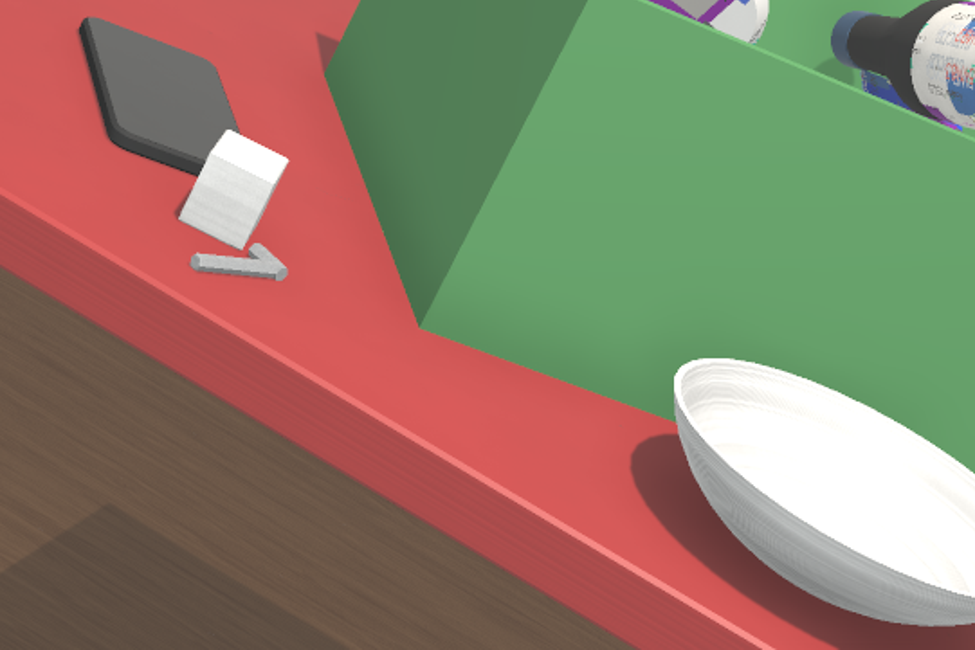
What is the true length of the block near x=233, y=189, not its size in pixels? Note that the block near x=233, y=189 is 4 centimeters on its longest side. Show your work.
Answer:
Real size ≈ 4.0 cm (as stated)
So the length is 4.0 cm.
